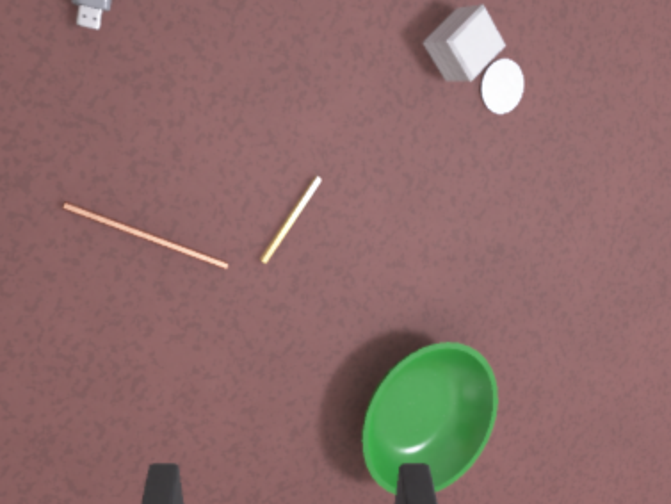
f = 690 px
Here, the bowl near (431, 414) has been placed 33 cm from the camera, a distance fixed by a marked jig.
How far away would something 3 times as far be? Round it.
99 cm.
